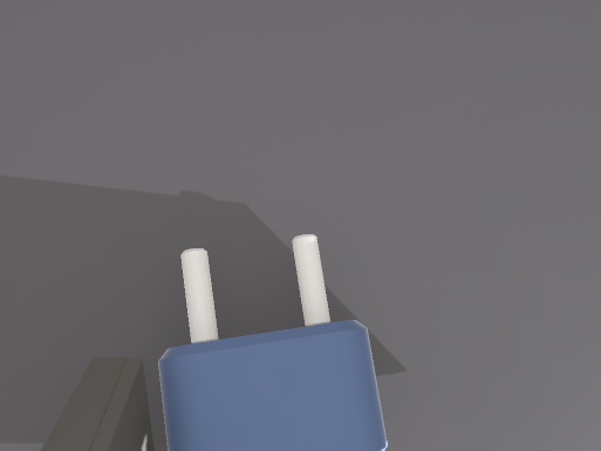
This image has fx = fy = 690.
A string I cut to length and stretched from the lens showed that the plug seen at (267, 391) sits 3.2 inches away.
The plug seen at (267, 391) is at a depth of 3.2 inches.
